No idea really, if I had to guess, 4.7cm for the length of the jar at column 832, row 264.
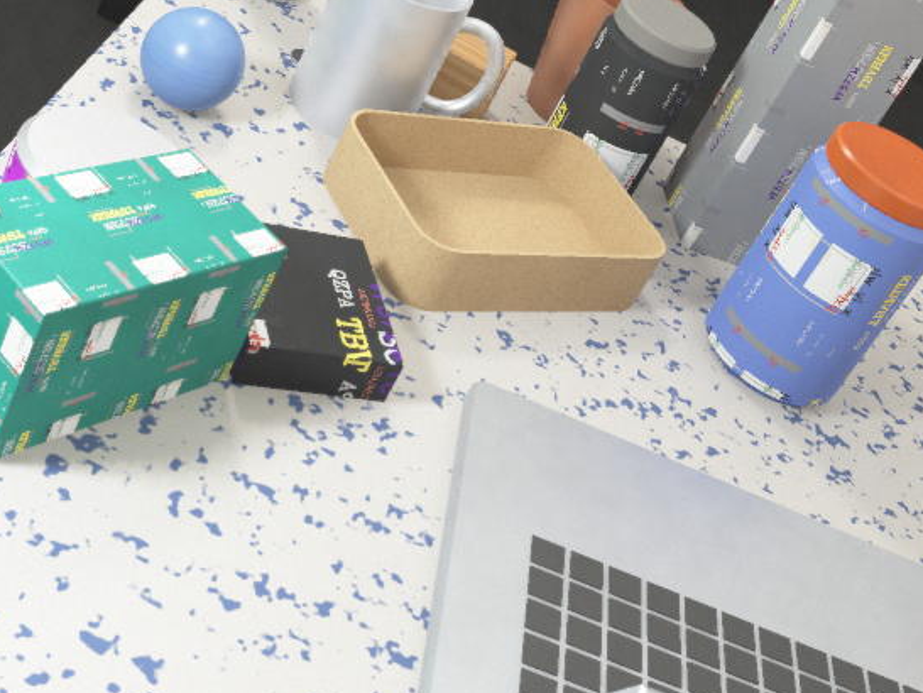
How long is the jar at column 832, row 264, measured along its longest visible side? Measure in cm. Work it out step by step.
Depth ≈ 87.1 cm
Endpoints: (753, 388), (914, 146)
Size in pixels = √((914 - 753)² + (388 - 146)²) = 291 px
Focal length ≈ 1540 px
True size = depth × size in pixels / focal length = 87.1 × 291 / 1540 = 16.5 cm
